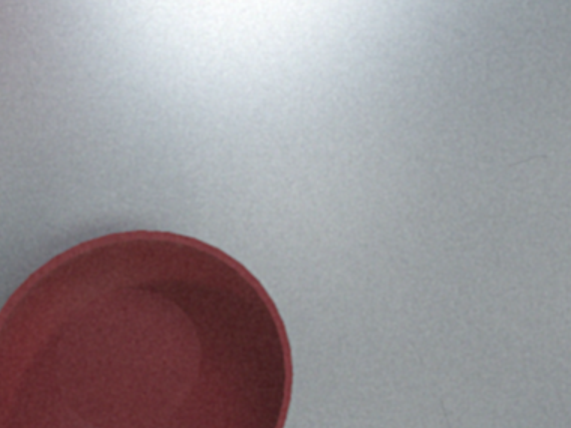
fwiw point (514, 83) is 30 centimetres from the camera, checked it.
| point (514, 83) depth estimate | 30 centimetres |
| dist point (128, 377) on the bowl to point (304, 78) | 14 centimetres |
